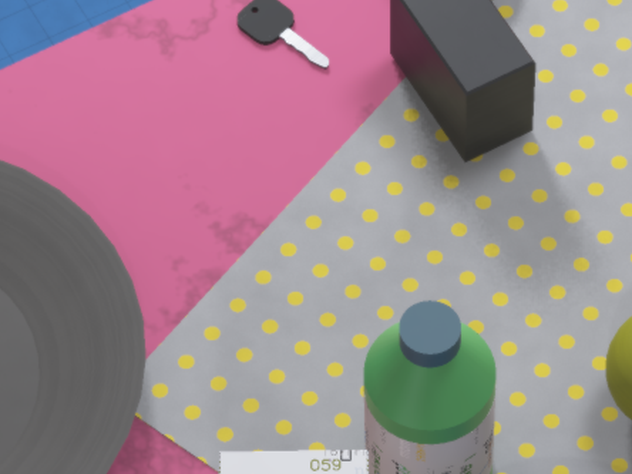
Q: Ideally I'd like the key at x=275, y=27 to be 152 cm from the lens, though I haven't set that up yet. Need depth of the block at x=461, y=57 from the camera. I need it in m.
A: Maybe 1.93m.
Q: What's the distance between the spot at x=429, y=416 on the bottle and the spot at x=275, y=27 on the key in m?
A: approx 0.33m
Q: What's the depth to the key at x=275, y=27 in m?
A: The key at x=275, y=27 sits about 2.02m away.
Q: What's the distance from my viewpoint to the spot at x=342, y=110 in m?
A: Roughly 1.99m from the viewpoint.
